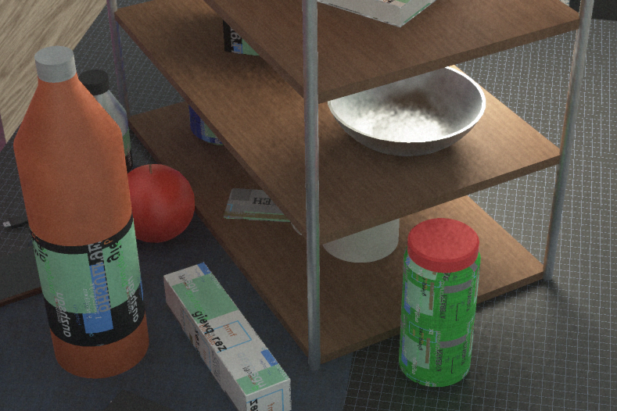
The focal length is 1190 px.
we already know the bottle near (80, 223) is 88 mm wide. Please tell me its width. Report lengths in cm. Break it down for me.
True size ≈ 8.8 cm (from the question)
So the width is 8.8 cm.
